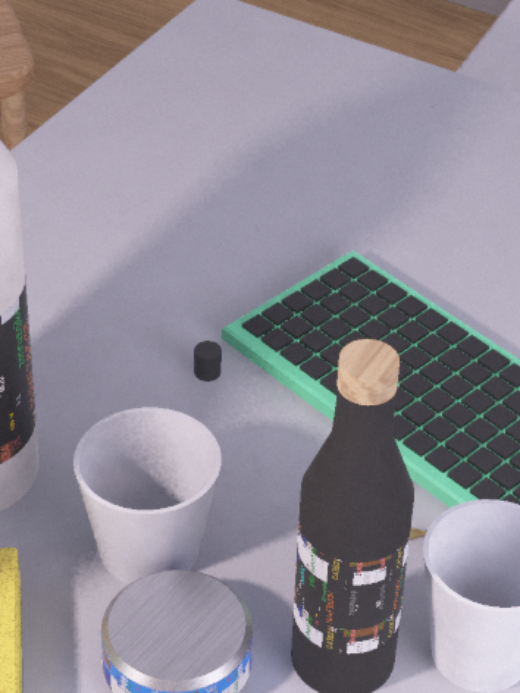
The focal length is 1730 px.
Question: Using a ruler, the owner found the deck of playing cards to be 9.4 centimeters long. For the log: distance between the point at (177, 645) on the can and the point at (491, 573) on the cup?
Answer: 19 centimeters

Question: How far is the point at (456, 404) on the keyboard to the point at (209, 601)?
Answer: 24 centimeters

